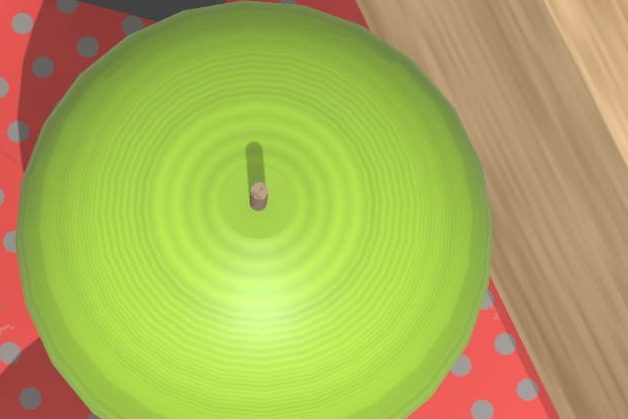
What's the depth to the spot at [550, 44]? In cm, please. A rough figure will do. 115 centimetres
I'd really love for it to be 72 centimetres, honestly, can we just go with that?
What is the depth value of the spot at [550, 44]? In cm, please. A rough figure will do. 115 centimetres
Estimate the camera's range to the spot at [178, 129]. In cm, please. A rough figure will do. 39 centimetres
